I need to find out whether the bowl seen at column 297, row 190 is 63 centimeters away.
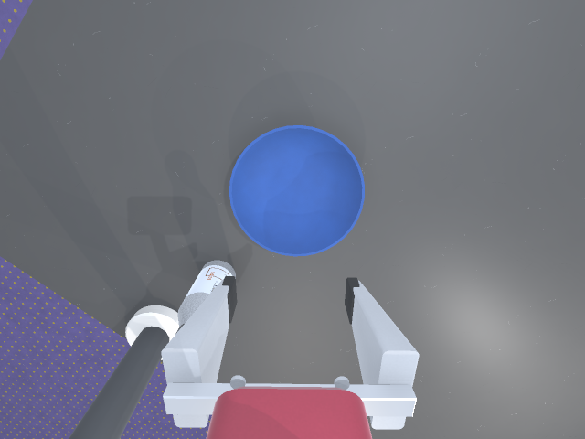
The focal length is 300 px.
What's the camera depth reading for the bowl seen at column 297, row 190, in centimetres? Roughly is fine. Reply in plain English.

That's 38 centimeters.

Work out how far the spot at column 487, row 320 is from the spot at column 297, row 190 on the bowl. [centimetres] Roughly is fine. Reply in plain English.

35 centimeters

